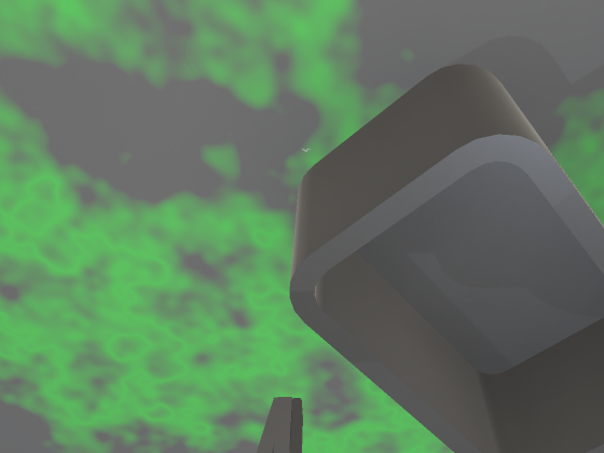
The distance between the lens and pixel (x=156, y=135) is 15.5 cm.
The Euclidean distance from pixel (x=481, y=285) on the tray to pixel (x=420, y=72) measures 6.4 cm.
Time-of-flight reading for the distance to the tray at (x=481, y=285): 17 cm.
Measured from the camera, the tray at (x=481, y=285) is 17 cm away.
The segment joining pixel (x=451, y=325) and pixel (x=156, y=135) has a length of 9.7 cm.
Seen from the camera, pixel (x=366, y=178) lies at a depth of 12.8 cm.
